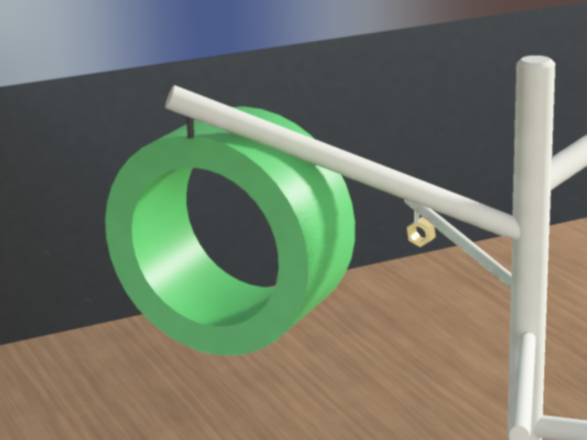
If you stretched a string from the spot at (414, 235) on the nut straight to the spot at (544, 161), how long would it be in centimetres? 13.8 centimeters
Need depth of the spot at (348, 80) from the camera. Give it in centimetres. 498.7 centimeters
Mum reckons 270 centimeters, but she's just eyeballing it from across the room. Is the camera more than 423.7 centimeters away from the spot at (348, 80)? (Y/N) Y
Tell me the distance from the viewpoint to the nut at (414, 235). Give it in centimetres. 75.9 centimeters
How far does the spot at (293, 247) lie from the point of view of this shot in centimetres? 61.1 centimeters
